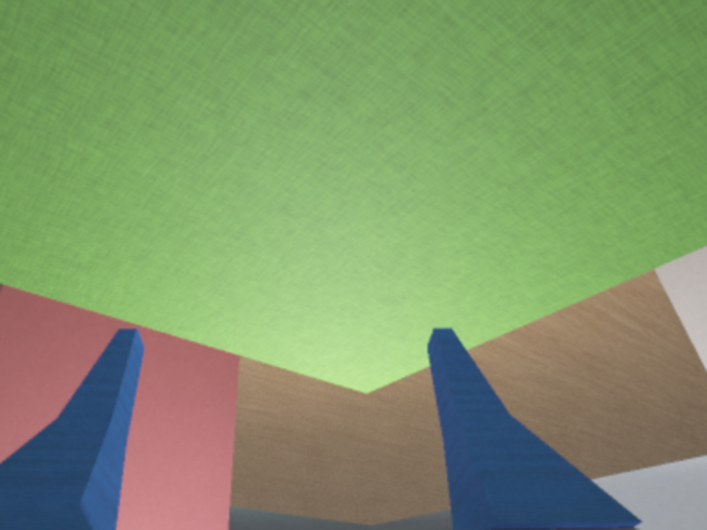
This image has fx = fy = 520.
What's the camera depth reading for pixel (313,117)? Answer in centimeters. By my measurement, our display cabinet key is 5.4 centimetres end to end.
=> 43.2
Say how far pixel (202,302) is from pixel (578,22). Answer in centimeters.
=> 51.4
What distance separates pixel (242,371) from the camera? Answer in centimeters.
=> 241
